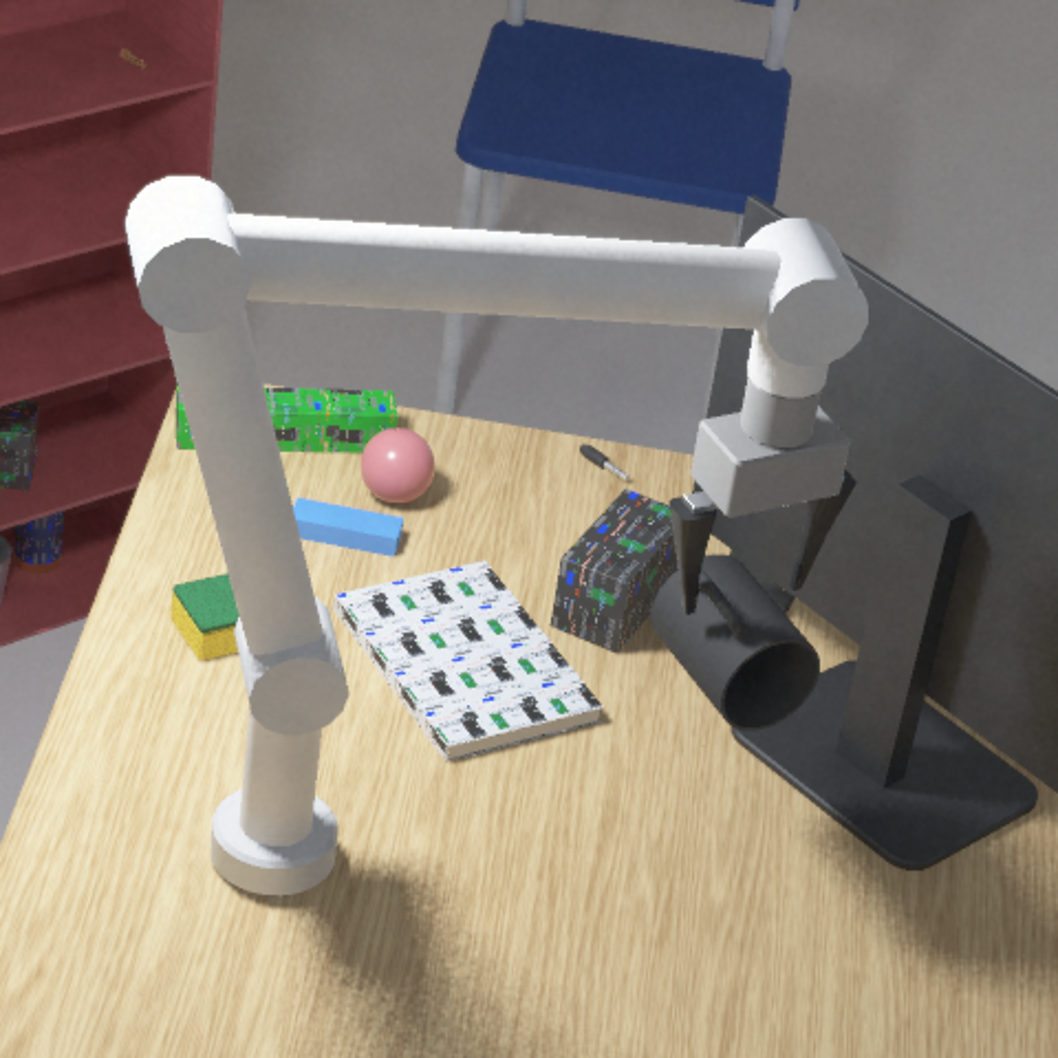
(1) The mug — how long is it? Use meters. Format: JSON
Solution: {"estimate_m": 0.12}
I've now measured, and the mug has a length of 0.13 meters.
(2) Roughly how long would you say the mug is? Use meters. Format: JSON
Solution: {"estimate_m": 0.13}
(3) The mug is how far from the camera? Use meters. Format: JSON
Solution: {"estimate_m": 2.52}
